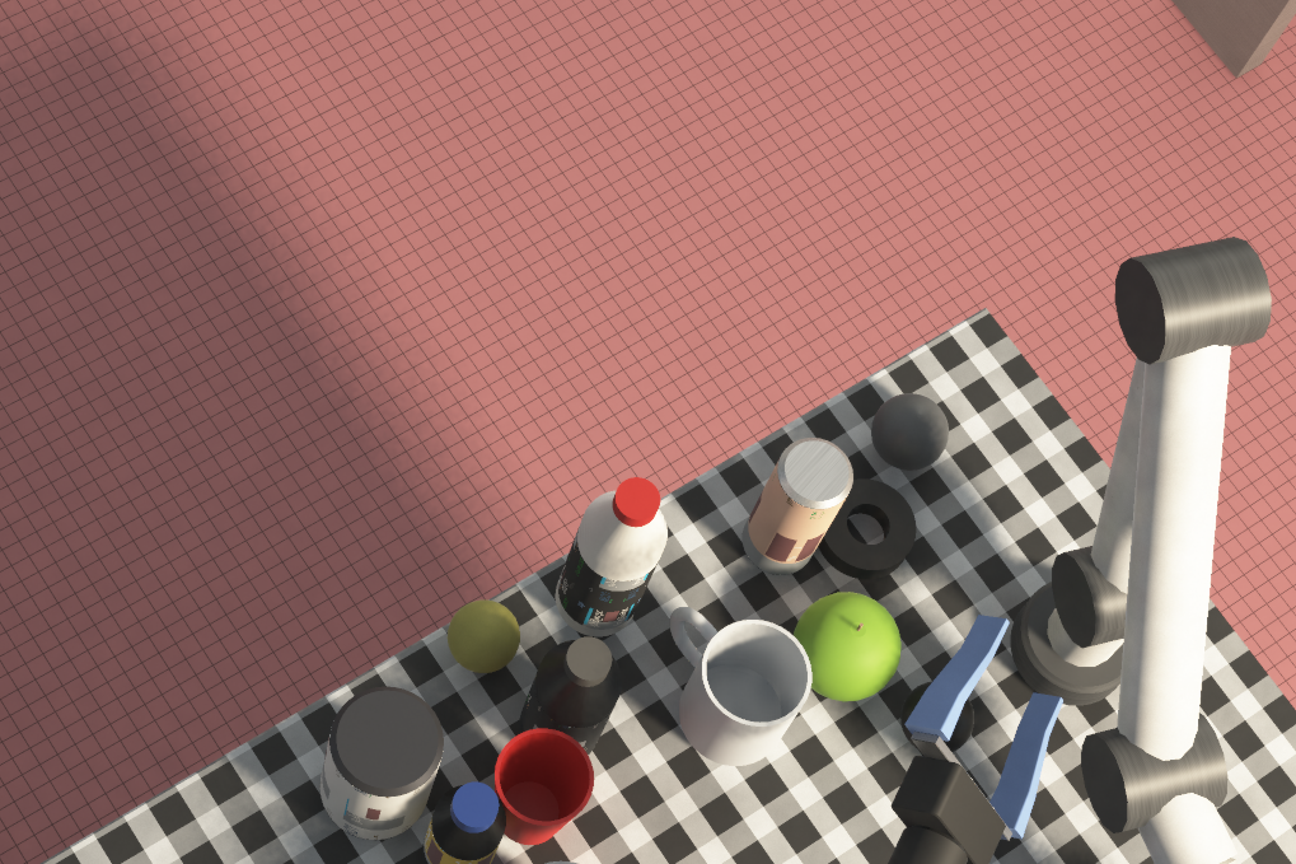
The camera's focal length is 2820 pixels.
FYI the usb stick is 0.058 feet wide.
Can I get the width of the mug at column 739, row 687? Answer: about 0.3 feet
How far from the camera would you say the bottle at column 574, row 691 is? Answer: about 6.1 feet
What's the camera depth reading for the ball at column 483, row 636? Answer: about 6.3 feet
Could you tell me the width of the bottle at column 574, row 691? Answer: about 0.2 feet
